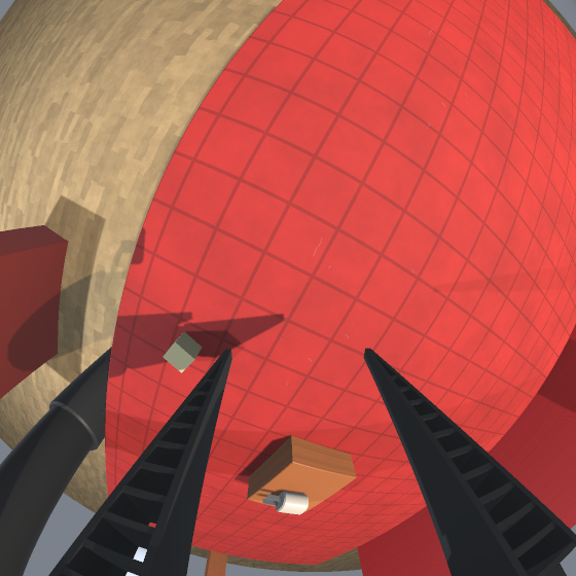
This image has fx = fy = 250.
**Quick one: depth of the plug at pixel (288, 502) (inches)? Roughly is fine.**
8 inches

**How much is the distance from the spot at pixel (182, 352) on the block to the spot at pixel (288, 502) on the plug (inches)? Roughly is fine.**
7 inches

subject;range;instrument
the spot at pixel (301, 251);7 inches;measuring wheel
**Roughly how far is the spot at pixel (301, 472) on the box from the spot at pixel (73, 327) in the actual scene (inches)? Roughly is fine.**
59 inches

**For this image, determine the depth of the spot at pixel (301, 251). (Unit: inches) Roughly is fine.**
7 inches

